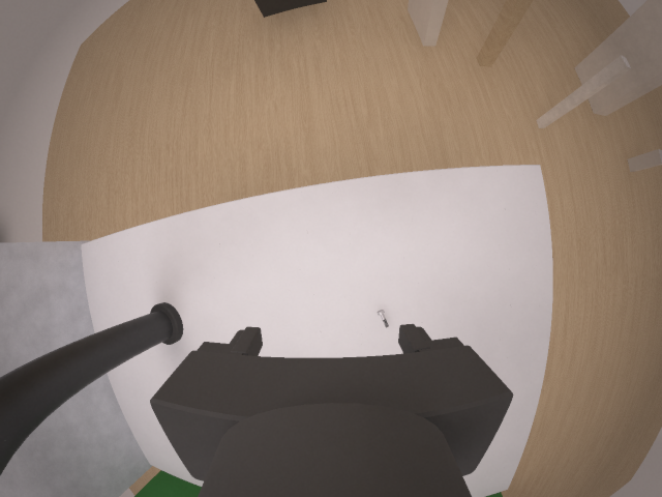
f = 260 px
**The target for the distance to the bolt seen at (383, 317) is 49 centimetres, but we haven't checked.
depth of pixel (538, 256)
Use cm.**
about 35 centimetres

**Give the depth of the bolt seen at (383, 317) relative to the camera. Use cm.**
about 38 centimetres

